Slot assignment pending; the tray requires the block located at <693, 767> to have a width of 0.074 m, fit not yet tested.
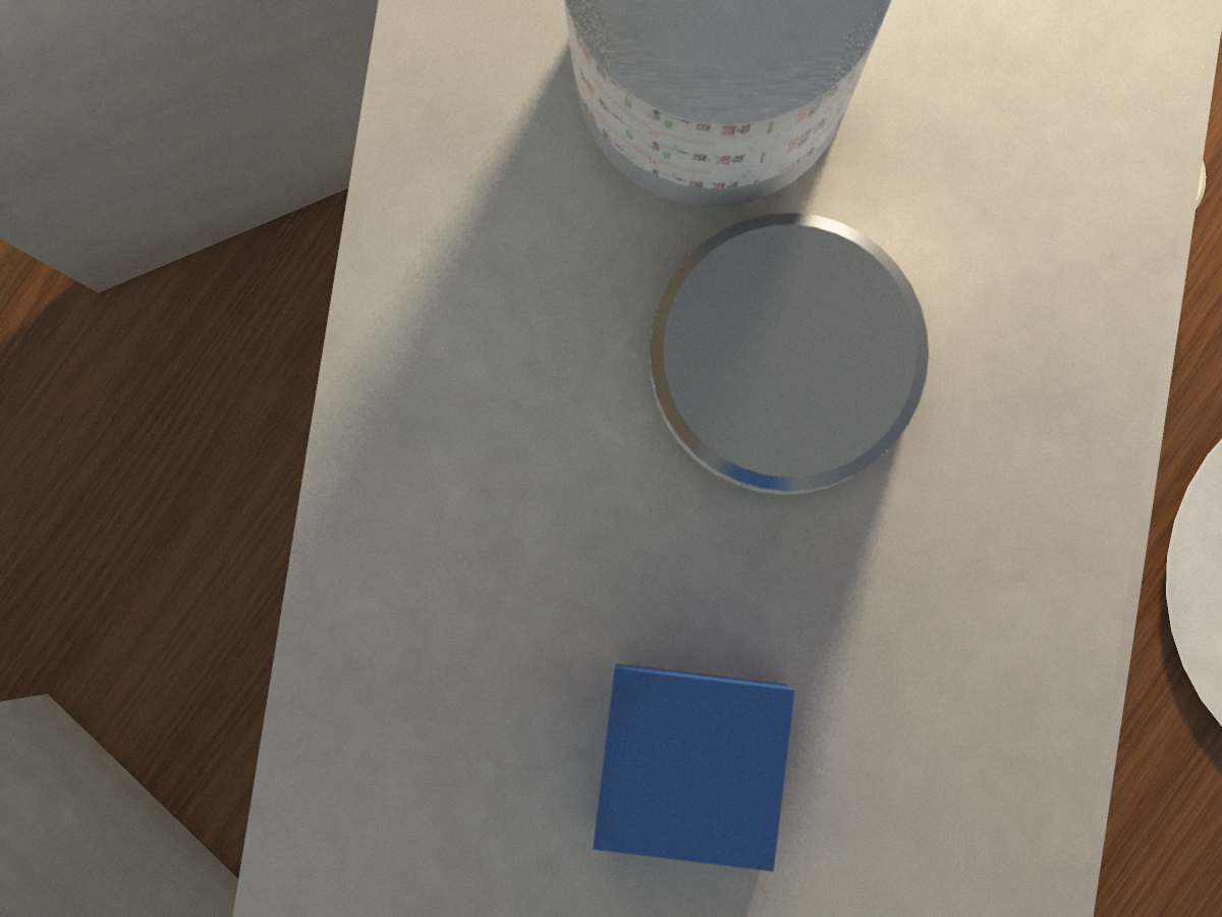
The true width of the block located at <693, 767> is 0.053 m.
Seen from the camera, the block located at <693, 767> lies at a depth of 0.816 m.
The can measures 0.084 m across.
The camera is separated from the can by 0.84 m.
